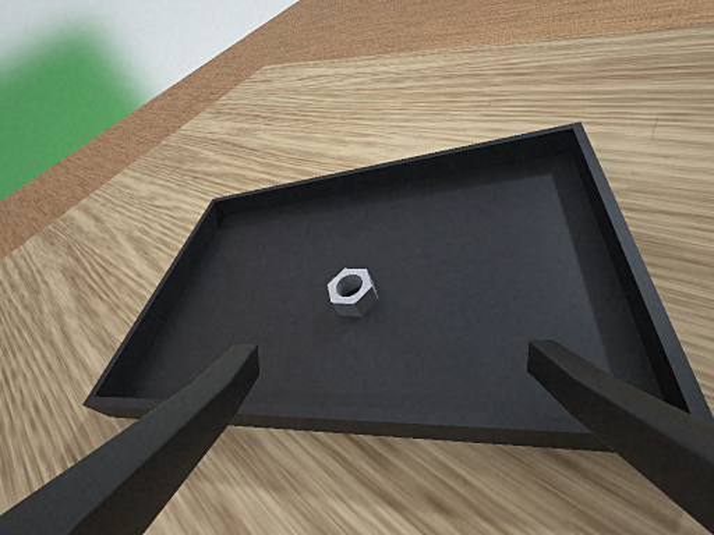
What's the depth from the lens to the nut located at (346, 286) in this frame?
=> approx. 226 mm
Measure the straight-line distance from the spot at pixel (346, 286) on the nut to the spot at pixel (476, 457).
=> approx. 116 mm
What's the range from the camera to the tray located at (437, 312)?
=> approx. 198 mm
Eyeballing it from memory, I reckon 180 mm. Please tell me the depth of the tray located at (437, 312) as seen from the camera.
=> approx. 198 mm
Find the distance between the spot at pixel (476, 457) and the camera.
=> approx. 150 mm
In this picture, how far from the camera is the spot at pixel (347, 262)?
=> approx. 248 mm
